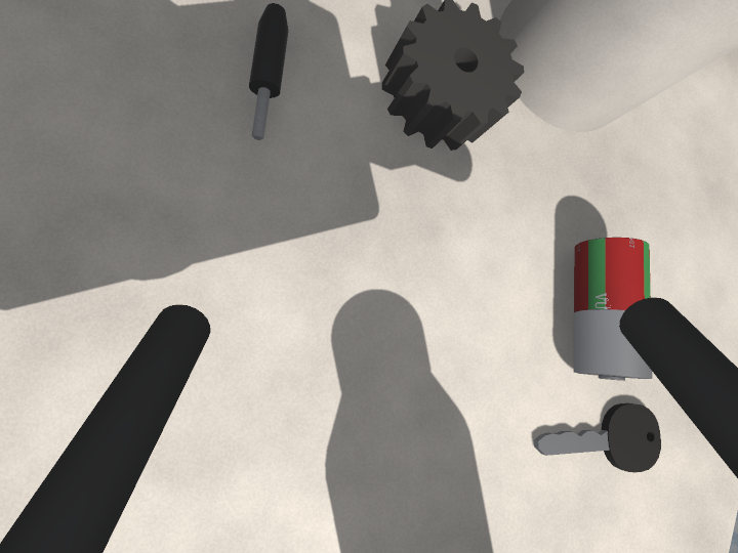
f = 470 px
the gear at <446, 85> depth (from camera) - 6.3in.
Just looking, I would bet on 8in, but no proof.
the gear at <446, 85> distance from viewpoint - 6.3in.
